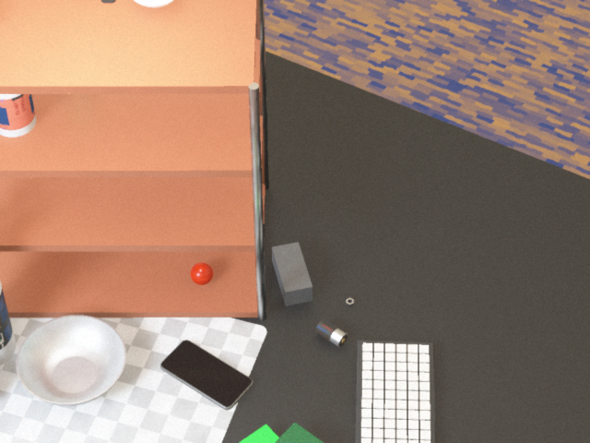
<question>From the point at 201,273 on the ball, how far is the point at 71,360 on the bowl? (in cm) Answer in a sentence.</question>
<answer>A string stretched from the point at 201,273 on the ball to the point at 71,360 on the bowl would measure 27 cm.</answer>
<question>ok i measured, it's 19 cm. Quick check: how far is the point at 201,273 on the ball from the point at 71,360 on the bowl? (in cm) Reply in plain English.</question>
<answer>Straight-line distance, the point at 201,273 on the ball to the point at 71,360 on the bowl: 19 cm.</answer>
